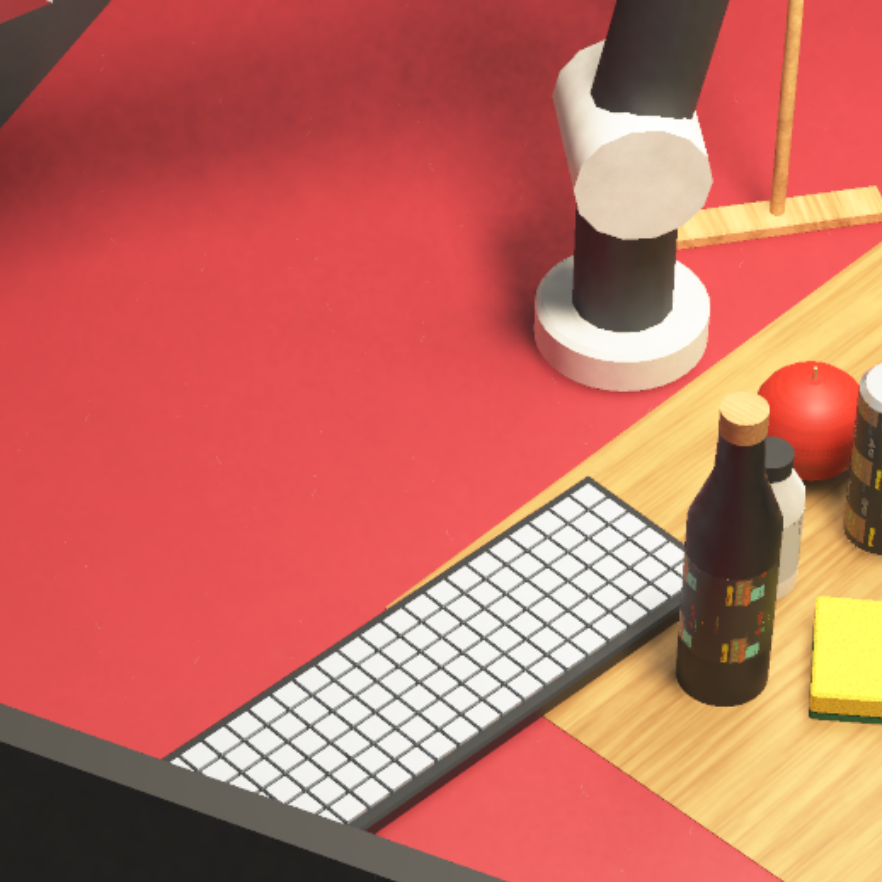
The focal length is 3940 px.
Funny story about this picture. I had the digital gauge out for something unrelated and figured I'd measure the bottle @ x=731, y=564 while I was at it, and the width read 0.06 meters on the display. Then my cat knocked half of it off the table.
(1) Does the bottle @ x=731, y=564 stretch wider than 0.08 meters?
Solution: No.
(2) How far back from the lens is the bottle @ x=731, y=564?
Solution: 2.43 meters from the camera.
